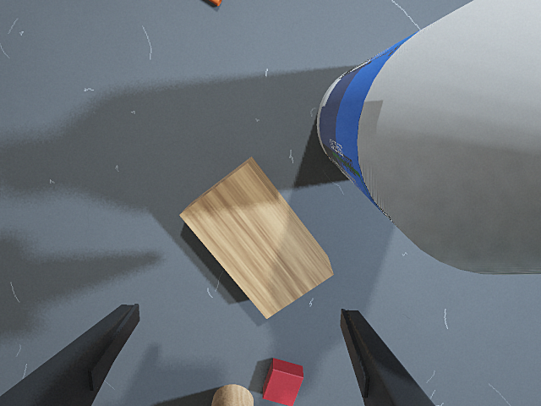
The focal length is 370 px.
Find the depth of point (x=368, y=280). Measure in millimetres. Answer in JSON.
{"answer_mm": 237}
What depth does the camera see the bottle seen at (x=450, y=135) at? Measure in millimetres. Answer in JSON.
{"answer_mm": 64}
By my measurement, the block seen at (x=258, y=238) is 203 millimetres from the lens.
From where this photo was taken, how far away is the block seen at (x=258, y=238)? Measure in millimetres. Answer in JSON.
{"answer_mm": 203}
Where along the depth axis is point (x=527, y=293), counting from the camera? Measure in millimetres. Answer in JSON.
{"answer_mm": 236}
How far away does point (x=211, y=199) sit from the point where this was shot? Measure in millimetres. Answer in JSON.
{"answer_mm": 198}
